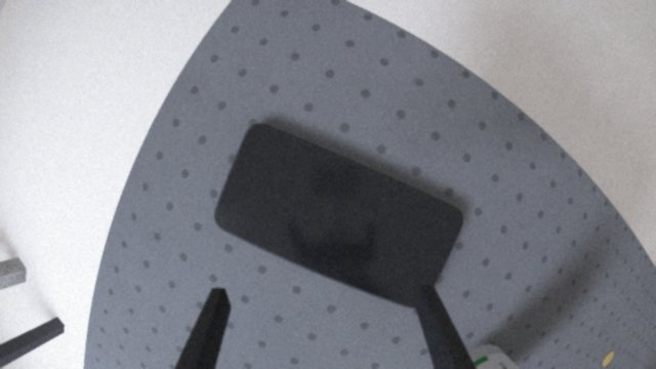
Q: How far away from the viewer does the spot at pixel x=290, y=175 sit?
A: about 0.173 meters
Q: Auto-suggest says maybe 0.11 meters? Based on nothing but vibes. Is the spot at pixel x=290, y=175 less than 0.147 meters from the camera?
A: no
